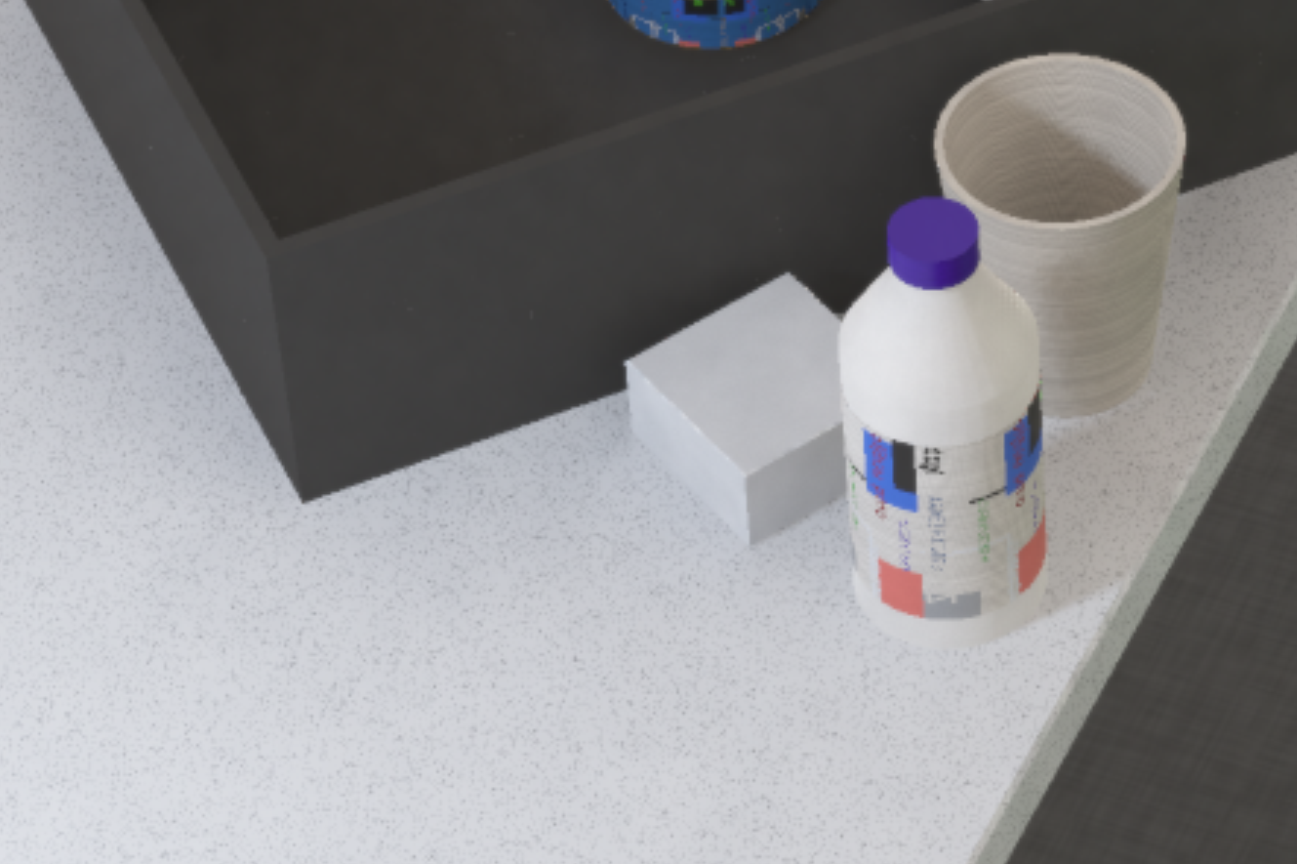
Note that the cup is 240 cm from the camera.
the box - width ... 7 cm
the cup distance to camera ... 240 cm
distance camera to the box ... 234 cm
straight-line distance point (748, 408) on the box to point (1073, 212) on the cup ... 14 cm
